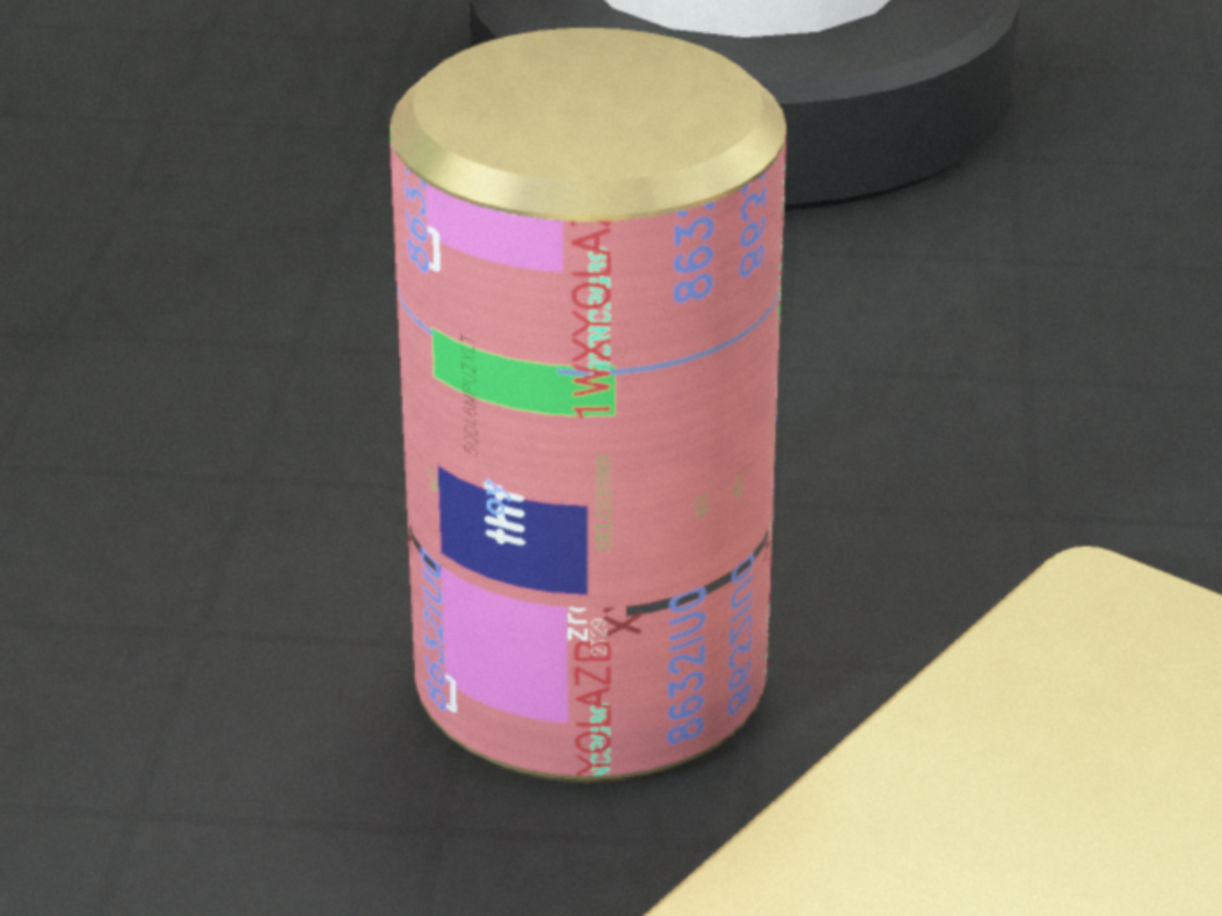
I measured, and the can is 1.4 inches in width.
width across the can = 1.4 inches
